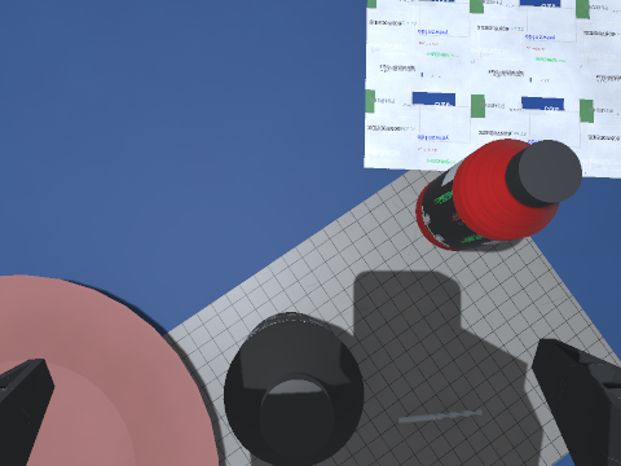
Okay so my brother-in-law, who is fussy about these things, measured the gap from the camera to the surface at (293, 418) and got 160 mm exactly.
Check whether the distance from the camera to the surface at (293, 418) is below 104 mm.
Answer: no
